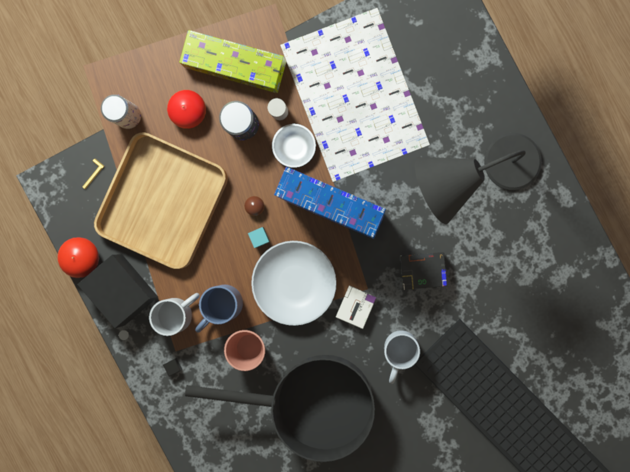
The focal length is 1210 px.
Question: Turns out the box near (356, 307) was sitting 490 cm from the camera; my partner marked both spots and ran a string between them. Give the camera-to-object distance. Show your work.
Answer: Distance from the camera: about 490.0 cm, as given
Answer: 490.0 cm
